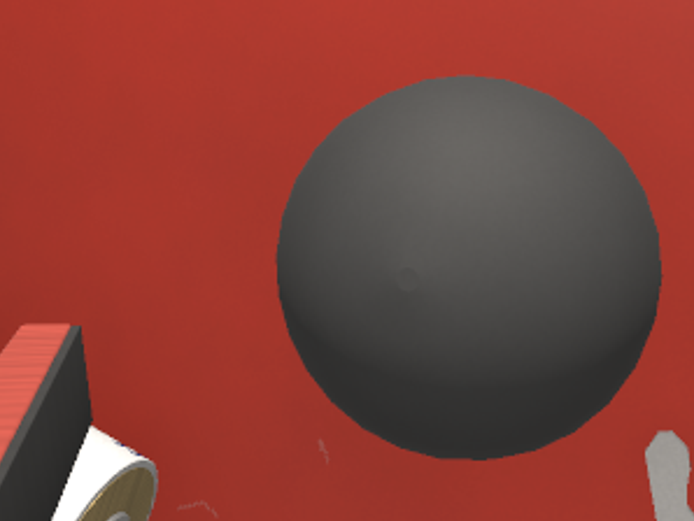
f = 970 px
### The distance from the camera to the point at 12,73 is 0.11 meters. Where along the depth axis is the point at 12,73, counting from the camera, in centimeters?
11 cm

